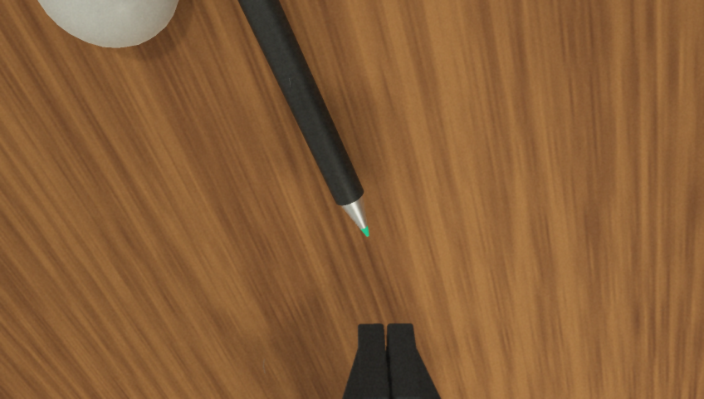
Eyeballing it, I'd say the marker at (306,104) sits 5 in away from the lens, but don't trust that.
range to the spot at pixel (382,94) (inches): 8
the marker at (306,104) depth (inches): 8
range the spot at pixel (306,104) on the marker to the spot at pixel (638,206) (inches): 6
